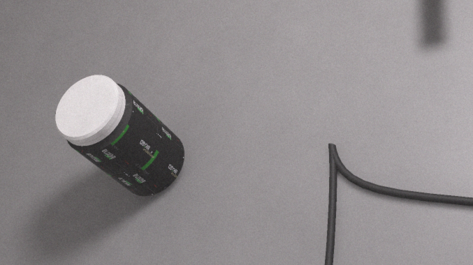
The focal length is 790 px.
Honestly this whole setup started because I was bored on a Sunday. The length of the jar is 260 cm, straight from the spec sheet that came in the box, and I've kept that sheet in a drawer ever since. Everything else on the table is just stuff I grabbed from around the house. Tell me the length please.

It looks closer to 13 cm, so I'd double-check that 260 cm.

